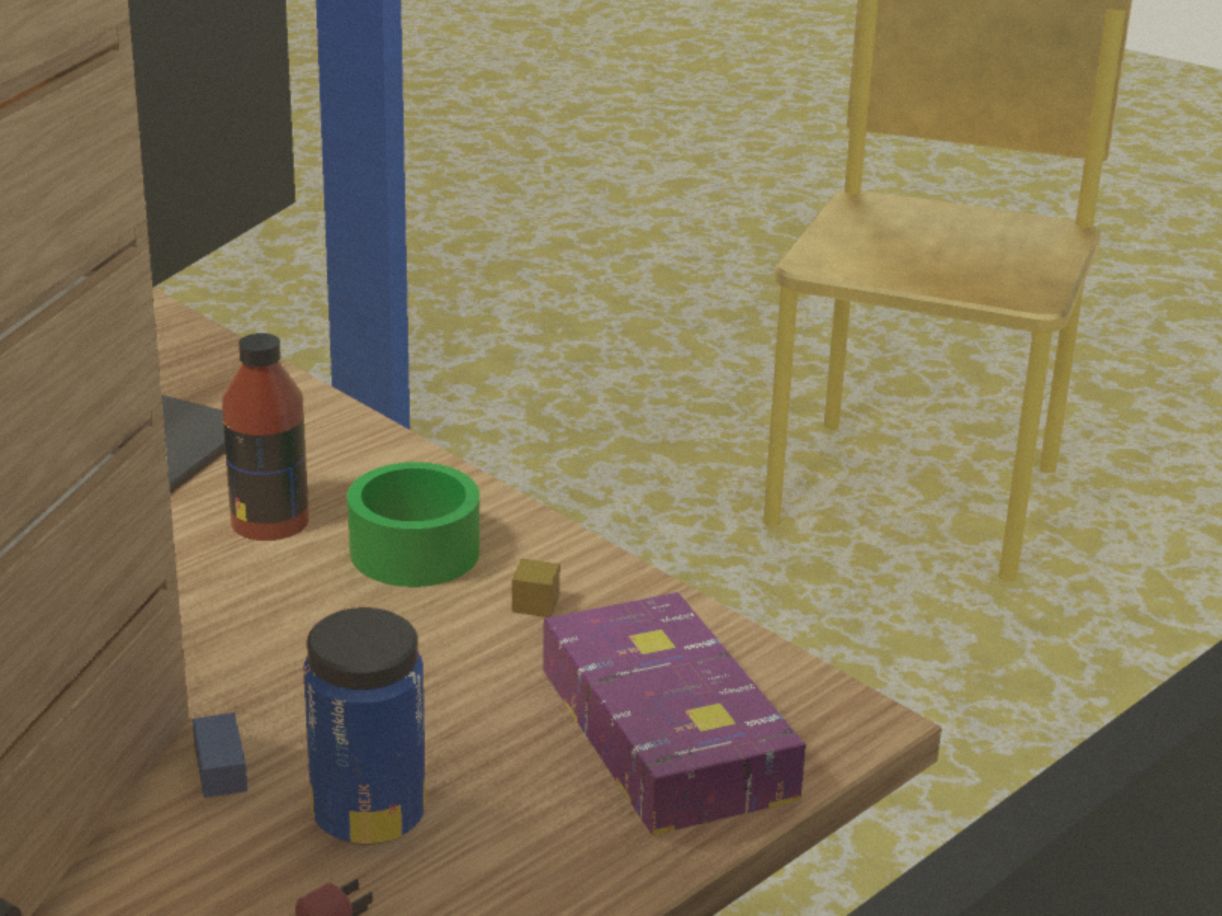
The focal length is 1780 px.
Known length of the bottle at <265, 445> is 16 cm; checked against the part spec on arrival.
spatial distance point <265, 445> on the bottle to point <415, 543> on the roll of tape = 13 cm
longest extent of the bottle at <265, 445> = 16 cm
